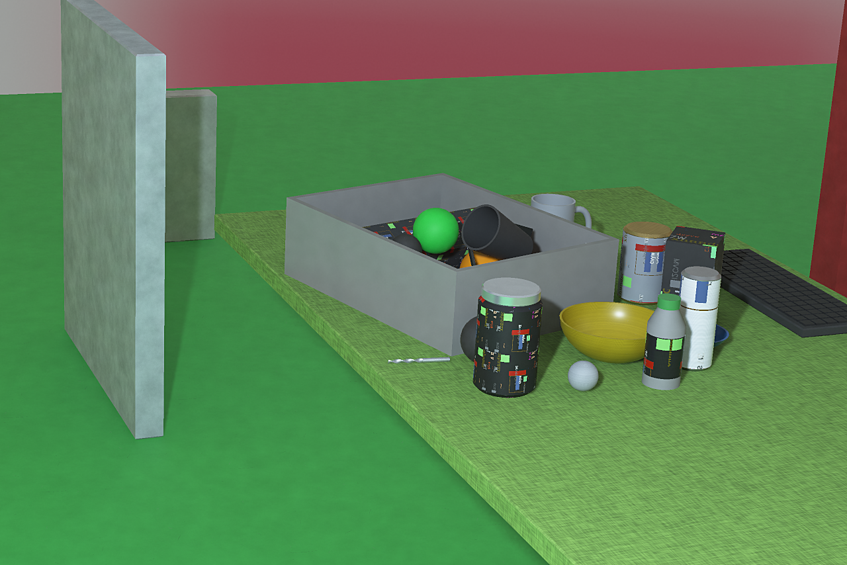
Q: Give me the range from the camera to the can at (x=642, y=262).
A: The camera is 8.6 feet from the can at (x=642, y=262).
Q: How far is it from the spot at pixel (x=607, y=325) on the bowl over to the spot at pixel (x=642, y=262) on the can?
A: I'd say 0.6 feet.
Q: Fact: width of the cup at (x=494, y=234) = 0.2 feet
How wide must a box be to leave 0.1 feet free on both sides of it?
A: Going by the figure you gave, it's 0.4 feet.
